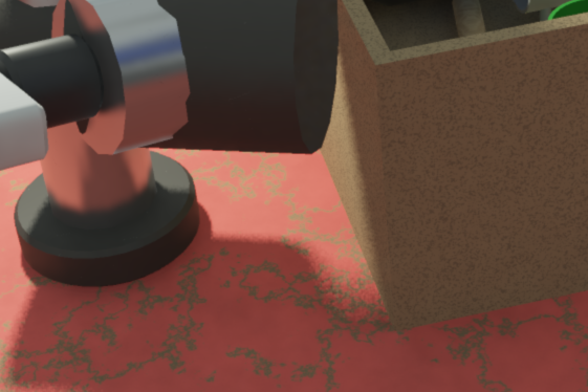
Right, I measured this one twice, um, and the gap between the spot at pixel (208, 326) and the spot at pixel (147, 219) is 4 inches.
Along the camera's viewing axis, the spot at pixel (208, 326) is 40 inches out.
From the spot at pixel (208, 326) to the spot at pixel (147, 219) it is 4 inches.
